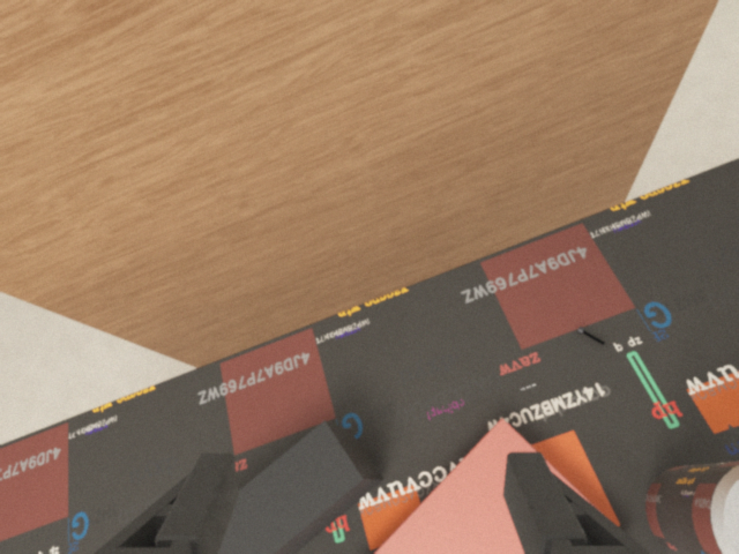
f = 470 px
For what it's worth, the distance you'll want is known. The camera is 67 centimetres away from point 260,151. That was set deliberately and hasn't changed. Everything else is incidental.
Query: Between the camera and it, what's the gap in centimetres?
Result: 67 centimetres
